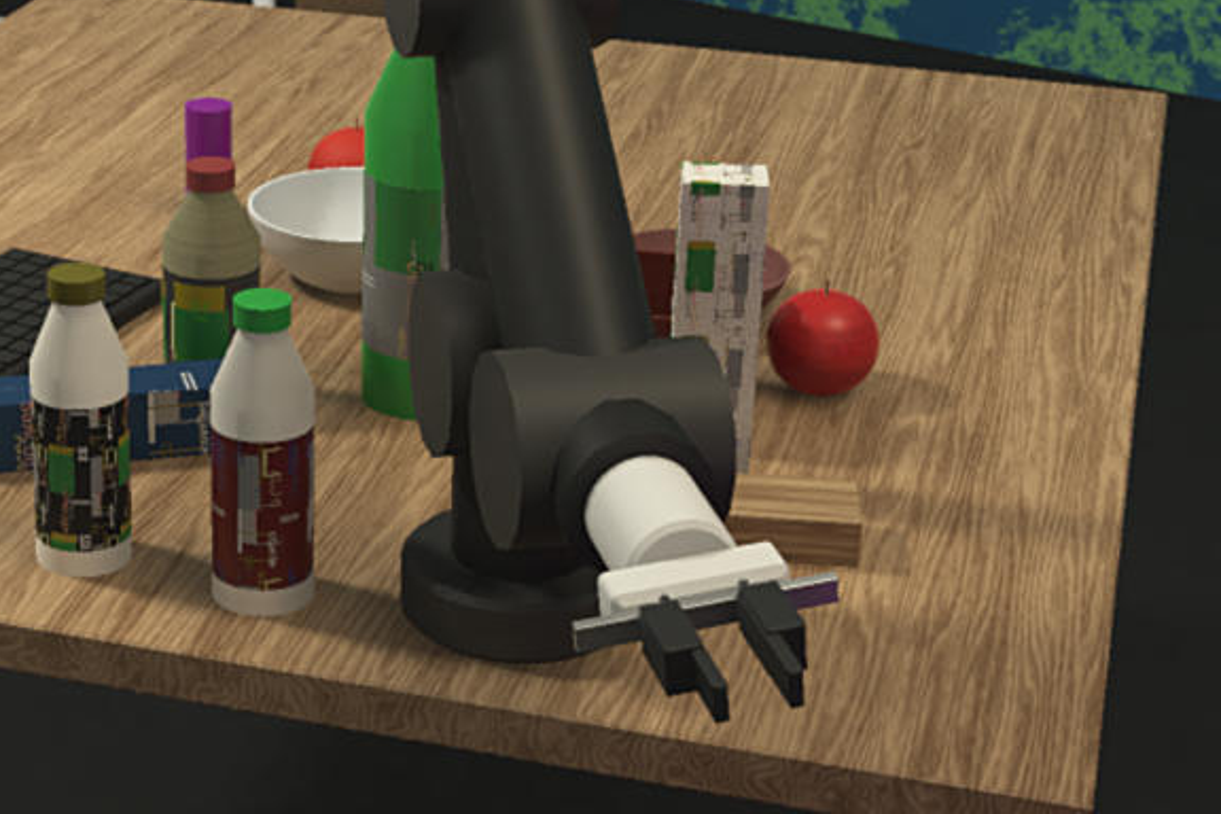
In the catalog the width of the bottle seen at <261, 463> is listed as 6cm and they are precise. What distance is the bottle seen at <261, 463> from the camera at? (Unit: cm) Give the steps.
Real size = 6.0 cm, as given
Edge pixels: (210, 452), (314, 452)
Apparent size = 314 - 210 = 104 px
Focal length ~ 2670 px
Distance from the camera = focal length * real size / apparent size = 2670 * 6.0 / 104 = 154.0 cm
